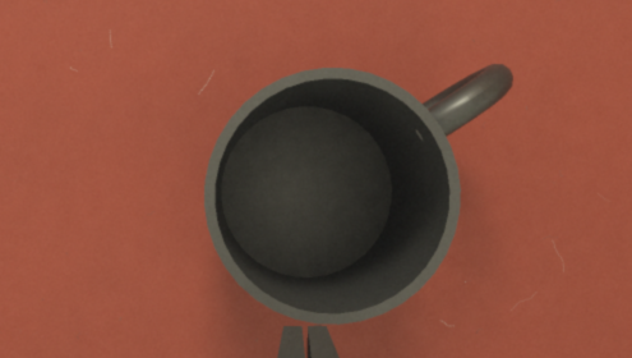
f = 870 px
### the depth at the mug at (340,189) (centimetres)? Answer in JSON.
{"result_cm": 33.5}

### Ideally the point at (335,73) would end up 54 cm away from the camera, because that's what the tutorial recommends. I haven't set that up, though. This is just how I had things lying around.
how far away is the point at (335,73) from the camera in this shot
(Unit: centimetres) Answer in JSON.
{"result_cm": 24.3}

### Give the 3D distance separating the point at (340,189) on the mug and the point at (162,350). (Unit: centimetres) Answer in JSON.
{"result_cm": 9.3}

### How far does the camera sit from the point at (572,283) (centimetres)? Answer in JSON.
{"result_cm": 34.8}

